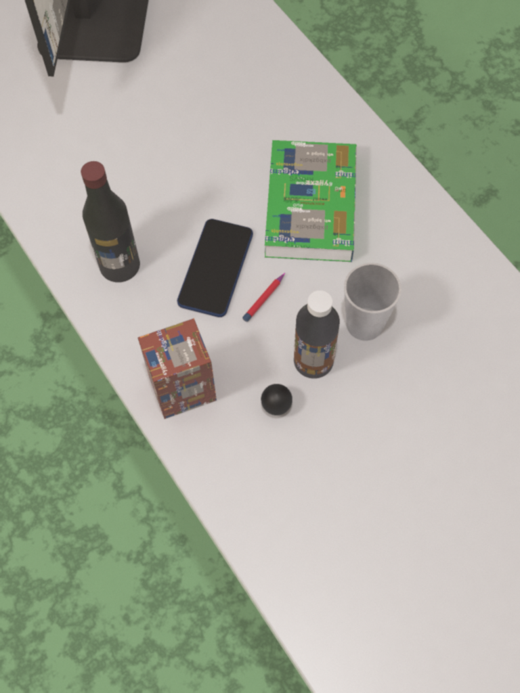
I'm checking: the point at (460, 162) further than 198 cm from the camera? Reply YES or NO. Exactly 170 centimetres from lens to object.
NO
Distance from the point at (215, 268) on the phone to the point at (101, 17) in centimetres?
39.6 cm
